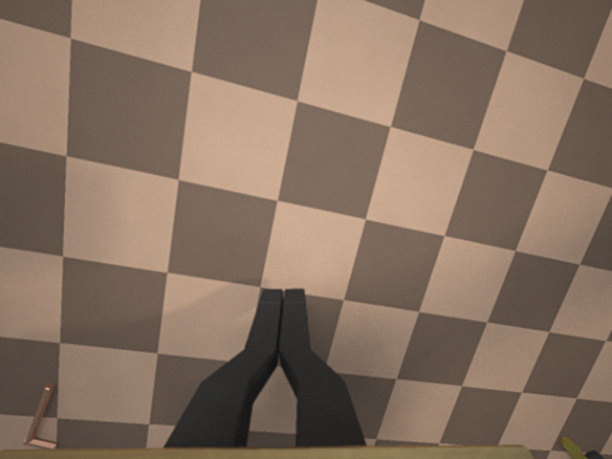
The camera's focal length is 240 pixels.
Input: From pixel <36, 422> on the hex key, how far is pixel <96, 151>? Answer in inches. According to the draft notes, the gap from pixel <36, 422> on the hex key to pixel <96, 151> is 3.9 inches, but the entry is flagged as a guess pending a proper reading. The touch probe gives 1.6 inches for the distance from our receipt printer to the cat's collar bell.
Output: 5.4
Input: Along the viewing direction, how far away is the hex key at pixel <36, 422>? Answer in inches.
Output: 4.7
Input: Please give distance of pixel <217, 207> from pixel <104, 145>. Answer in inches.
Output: 2
